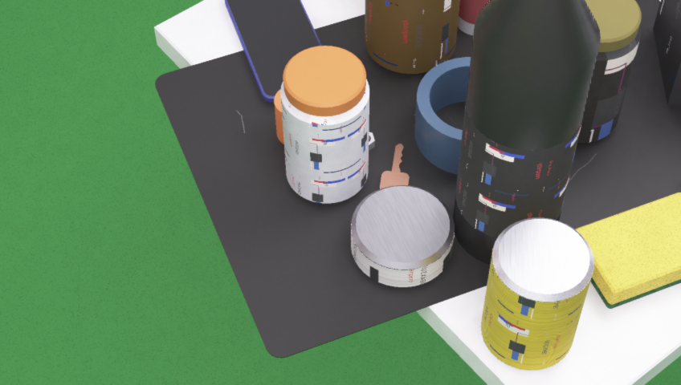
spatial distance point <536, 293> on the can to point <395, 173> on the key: 9.3 inches
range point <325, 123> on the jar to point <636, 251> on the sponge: 10.7 inches
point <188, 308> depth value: 68.4 inches
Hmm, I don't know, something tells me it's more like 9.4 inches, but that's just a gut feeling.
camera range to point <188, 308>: 68.4 inches
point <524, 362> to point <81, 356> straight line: 35.6 inches
